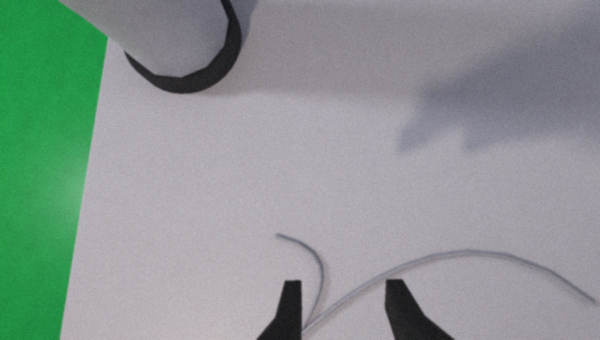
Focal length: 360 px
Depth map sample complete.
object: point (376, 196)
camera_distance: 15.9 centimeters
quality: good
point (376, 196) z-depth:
15.9 centimeters.
